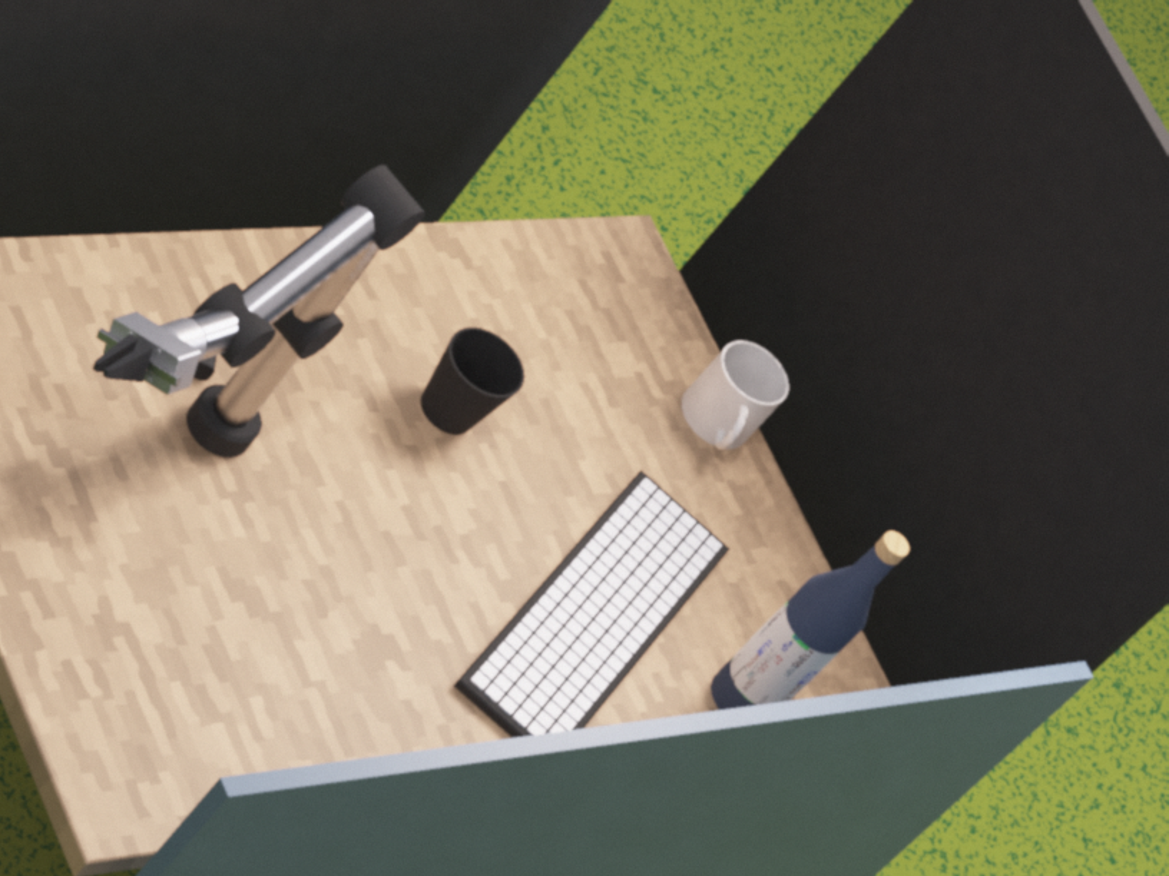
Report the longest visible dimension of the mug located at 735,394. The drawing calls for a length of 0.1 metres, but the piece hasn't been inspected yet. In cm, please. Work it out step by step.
Depth ~ 462.8 cm
Opposite edges: (699, 434), (770, 355)
Span in pixels = sqrt((770 - 699)**2 + (434 - 355)**2) = 106 px
Focal length ~ 4150 px
True span = depth * span in pixels / focal length = 462.8 * 106 / 4150 = 11.8 cm
